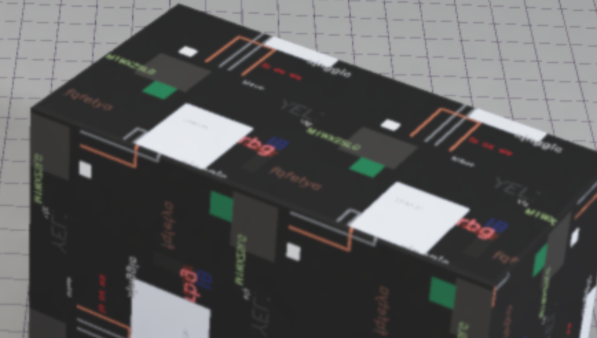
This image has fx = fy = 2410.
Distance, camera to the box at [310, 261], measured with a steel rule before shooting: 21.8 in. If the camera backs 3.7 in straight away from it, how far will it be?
25.5 in
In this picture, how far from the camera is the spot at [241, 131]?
About 22.6 in
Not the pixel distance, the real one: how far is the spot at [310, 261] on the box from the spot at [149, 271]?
About 1.9 in
